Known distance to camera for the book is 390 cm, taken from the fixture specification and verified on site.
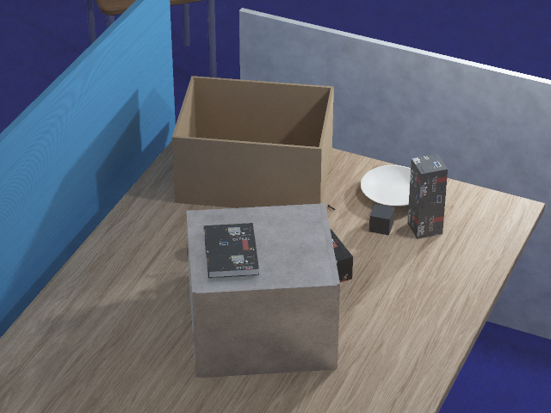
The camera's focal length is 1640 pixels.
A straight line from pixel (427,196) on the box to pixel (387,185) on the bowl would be 28 cm long.
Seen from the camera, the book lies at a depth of 390 cm.
